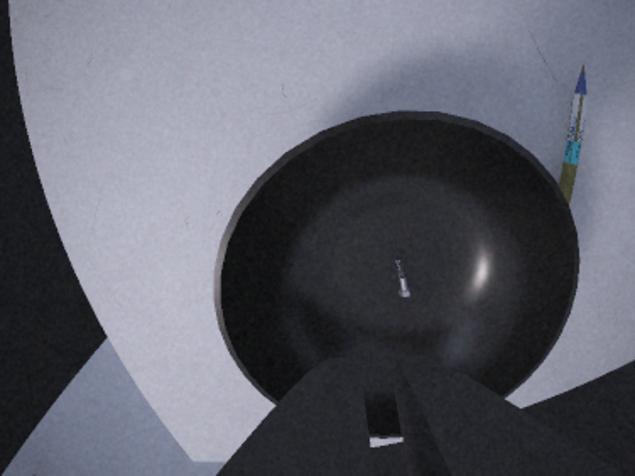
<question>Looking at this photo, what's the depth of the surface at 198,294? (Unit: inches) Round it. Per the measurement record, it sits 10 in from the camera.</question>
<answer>10 in.</answer>
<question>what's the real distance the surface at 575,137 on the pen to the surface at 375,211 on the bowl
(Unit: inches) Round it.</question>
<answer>Approximately 6 in.</answer>
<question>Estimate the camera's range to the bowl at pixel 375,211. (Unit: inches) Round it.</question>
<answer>Approximately 9 in.</answer>
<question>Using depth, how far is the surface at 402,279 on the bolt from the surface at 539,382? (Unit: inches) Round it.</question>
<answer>Approximately 7 in.</answer>
